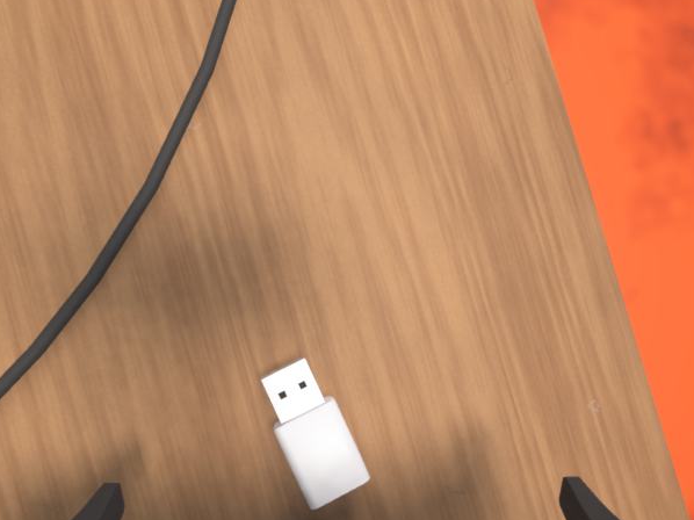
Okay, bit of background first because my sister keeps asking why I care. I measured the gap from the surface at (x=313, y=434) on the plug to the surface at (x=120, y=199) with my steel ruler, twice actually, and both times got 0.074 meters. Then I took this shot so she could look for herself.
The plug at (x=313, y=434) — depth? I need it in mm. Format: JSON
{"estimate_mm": 133}
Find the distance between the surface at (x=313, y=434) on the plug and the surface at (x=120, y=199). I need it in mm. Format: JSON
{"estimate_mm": 74}
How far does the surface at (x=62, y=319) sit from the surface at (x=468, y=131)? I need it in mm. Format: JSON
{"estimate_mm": 113}
